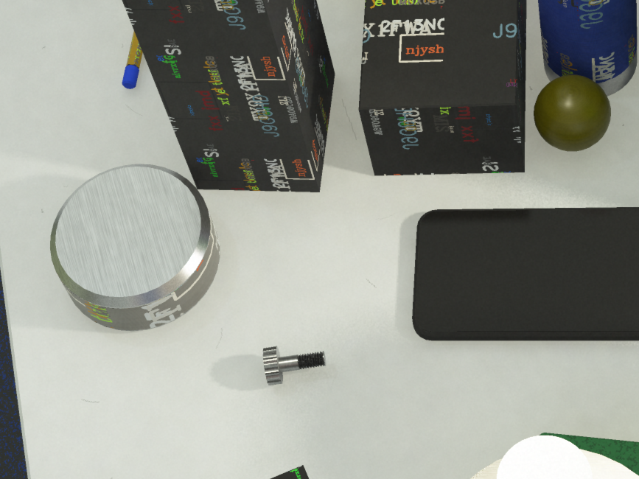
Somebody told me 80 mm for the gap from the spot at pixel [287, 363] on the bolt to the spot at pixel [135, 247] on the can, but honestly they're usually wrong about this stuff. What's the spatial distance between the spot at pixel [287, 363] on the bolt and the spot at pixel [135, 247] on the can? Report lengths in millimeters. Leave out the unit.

100

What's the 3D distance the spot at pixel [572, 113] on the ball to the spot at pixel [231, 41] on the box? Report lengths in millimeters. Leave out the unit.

189

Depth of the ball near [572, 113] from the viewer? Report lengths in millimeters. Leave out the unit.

1011

